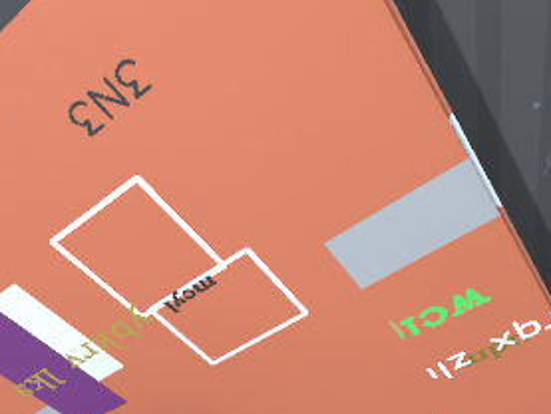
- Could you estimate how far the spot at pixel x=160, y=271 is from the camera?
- 92 mm
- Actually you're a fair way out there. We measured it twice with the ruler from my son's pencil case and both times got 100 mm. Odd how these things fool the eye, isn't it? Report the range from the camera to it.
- 100 mm
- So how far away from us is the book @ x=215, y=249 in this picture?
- 99 mm
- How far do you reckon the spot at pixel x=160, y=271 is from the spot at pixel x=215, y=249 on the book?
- 12 mm
